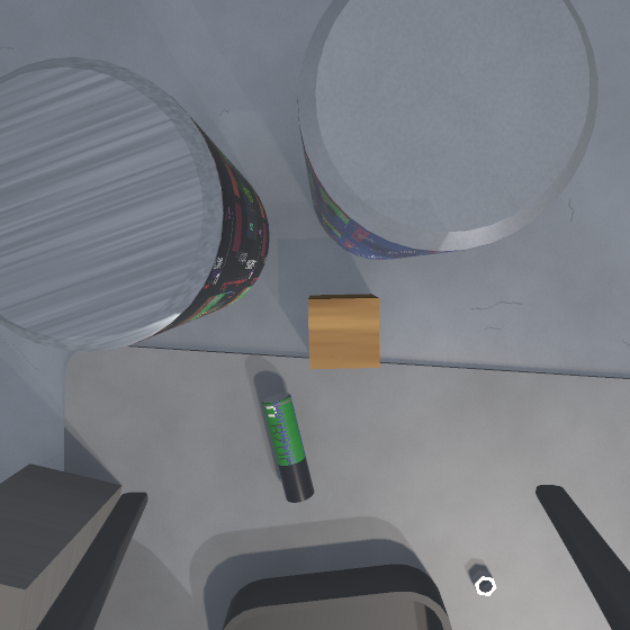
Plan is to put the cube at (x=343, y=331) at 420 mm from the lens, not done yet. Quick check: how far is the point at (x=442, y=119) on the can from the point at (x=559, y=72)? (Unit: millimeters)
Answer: 26
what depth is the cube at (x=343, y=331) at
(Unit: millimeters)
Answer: 197
